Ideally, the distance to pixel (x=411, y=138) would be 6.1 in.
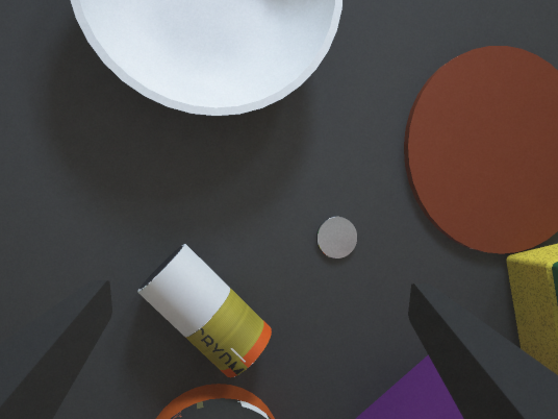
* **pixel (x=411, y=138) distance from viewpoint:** 8.2 in.
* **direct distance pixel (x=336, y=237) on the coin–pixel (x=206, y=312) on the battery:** 2.7 in.
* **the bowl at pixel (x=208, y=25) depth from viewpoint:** 7.3 in.
